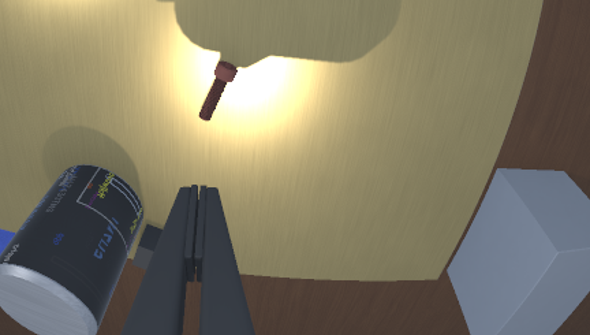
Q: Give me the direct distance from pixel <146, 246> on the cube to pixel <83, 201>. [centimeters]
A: Roughly 6.5 centimetres.
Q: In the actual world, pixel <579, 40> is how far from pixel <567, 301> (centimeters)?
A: Roughly 98.6 centimetres.
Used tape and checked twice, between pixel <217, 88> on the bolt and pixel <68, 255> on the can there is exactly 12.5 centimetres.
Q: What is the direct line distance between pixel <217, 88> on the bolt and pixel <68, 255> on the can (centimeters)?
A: 12.5 centimetres.
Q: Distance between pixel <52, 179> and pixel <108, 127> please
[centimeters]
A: Roughly 7.6 centimetres.
